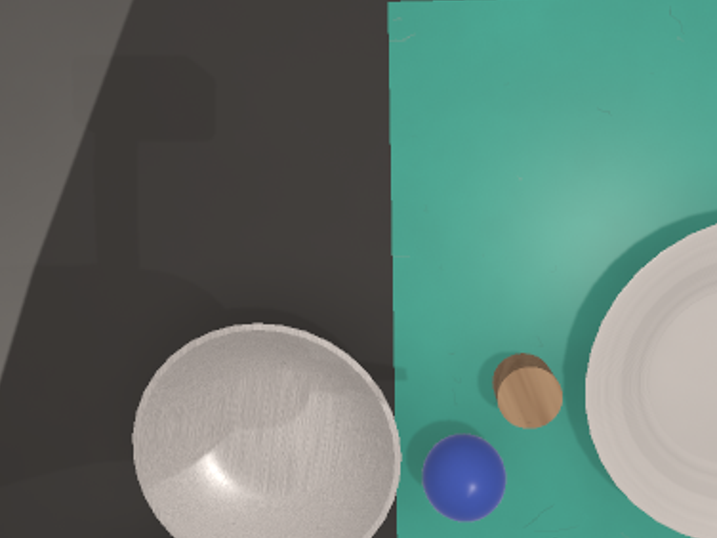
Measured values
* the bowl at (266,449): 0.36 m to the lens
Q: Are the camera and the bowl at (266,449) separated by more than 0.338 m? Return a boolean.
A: True
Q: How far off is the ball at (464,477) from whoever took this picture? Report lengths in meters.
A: 0.302
